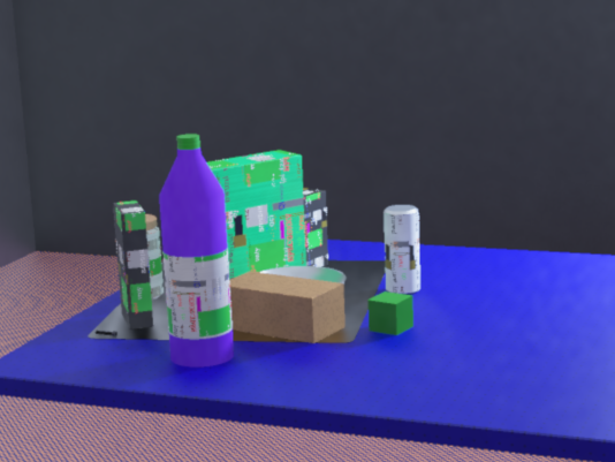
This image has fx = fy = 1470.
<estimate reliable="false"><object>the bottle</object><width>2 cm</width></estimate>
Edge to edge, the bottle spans 9 cm.
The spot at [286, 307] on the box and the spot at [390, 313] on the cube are 15 cm apart.
